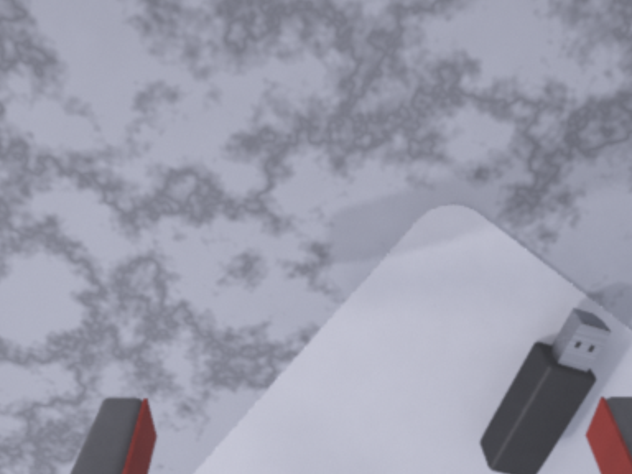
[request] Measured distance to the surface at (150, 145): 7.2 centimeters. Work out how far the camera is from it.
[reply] 7.2 centimeters
